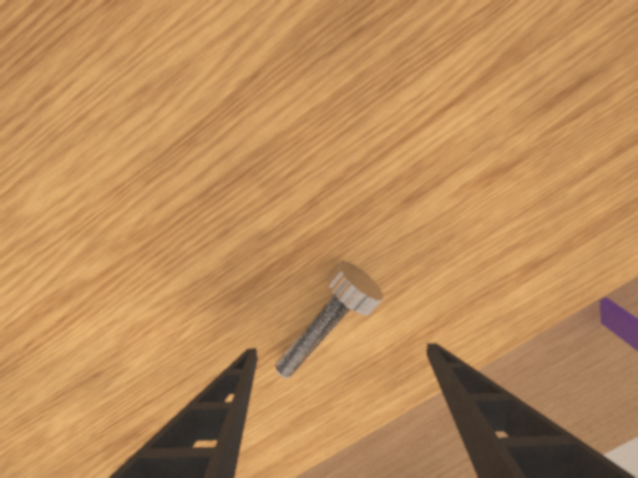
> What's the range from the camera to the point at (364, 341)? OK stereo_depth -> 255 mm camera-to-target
255 mm
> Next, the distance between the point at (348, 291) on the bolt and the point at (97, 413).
around 202 mm
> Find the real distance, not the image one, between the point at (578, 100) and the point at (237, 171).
around 200 mm
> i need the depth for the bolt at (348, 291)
around 179 mm
